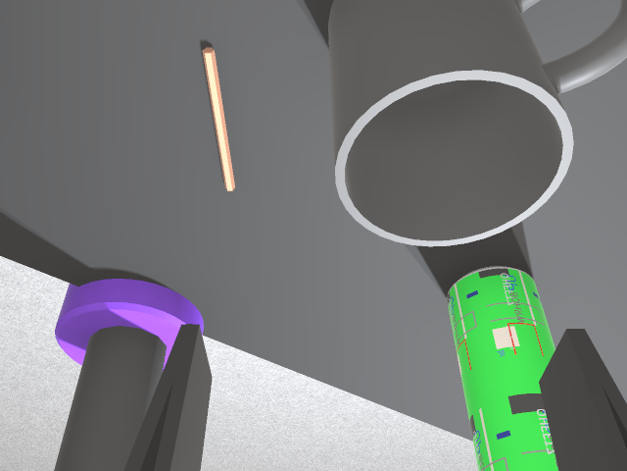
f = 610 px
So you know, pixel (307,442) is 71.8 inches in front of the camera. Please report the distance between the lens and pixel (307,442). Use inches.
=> 71.8 inches
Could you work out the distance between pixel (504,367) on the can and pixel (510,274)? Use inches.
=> about 2 inches
